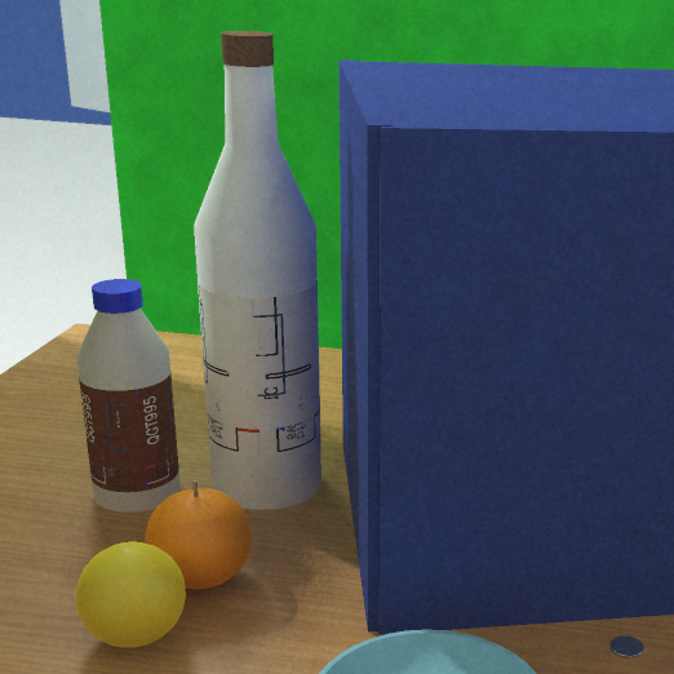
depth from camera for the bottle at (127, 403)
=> 27.4 inches
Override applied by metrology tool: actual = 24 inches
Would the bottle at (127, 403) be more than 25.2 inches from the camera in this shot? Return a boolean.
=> false
